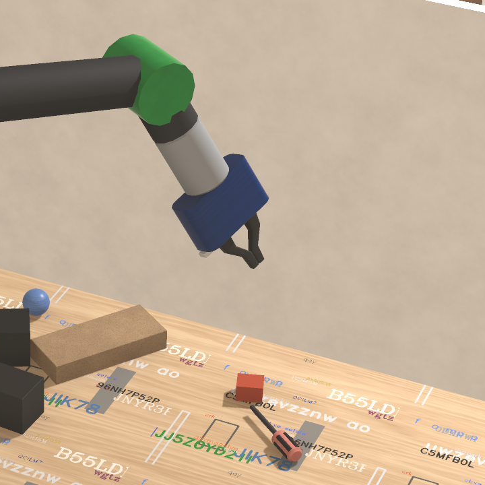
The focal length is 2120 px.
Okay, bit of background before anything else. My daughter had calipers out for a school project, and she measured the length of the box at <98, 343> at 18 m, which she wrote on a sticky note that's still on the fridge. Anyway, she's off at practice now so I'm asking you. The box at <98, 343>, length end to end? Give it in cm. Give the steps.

18 m can't be right, so I'll go by the picture.
Distance ≈ 282.2 cm
Opposite edges: (37, 364), (159, 323)
Size in the image = √((159 − 37)² + (364 − 323)²) = 129 px
Physical size = distance × size in the image ÷ focal length = 282.2 × 129 ÷ 2120 = 17.2 cm
